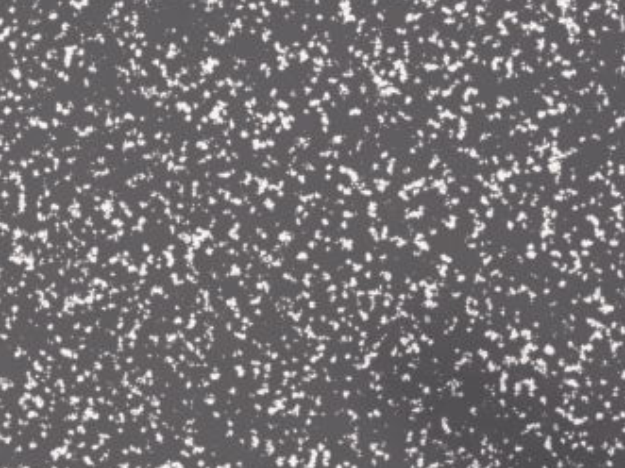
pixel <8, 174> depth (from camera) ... 28.3 cm
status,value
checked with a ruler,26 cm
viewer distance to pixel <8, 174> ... 26 cm
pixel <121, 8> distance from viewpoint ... 25.3 cm
